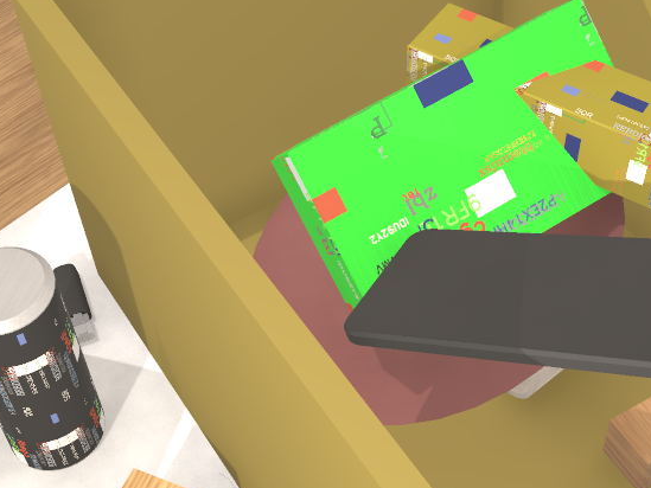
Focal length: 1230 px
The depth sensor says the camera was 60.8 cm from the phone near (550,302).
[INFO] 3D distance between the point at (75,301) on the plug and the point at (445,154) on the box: 32.6 cm
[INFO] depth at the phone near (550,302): 60.8 cm
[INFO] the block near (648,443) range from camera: 76.9 cm
